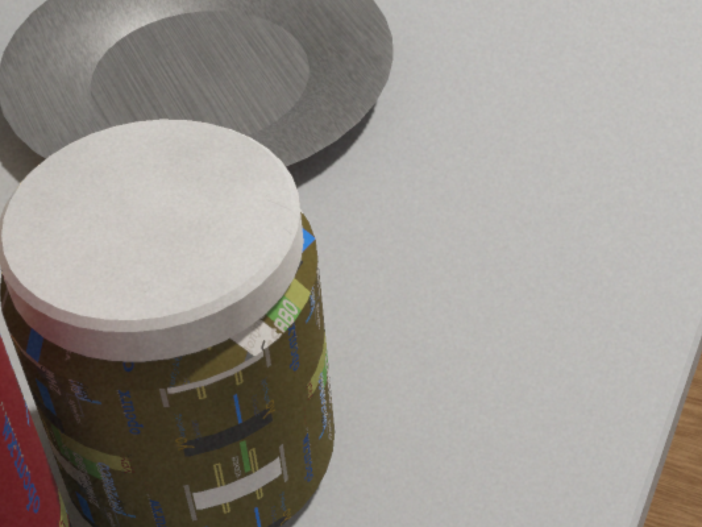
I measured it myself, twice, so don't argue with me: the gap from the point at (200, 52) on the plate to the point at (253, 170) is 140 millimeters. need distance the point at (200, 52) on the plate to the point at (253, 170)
It comes to 140 millimeters.
